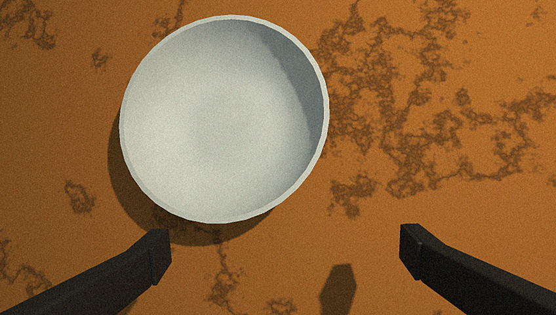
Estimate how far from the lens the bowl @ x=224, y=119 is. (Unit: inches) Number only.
8.6

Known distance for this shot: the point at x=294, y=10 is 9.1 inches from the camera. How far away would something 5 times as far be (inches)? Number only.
45.5

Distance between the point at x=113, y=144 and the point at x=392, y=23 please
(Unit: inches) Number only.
8.1

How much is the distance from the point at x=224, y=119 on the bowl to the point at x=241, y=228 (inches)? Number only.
2.8

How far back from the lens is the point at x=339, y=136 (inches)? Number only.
8.3

